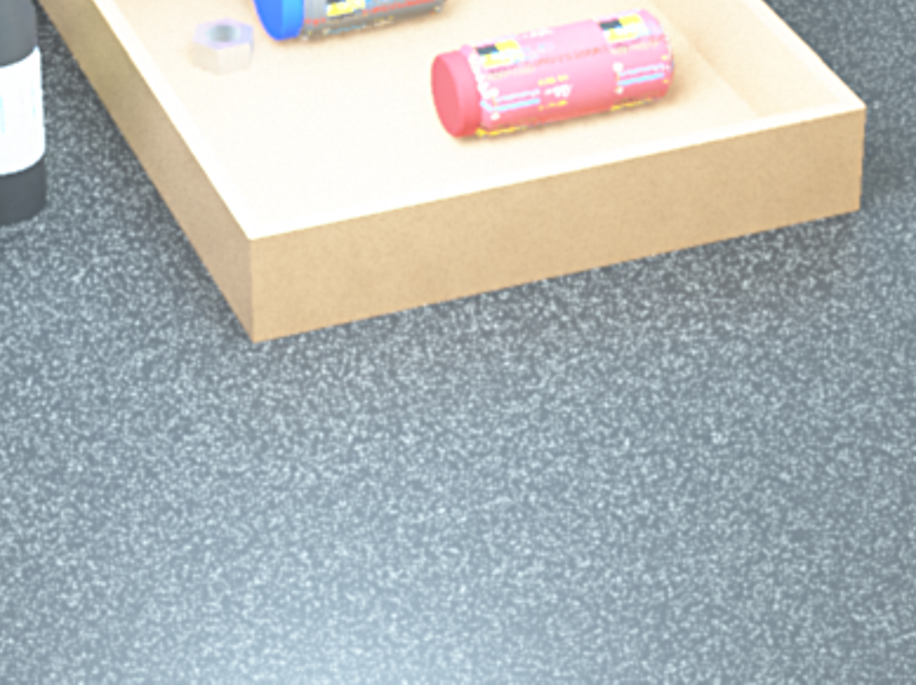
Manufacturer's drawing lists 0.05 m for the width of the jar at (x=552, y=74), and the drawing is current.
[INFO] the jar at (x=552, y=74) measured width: 0.05 m
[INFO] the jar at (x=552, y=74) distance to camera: 2.06 m
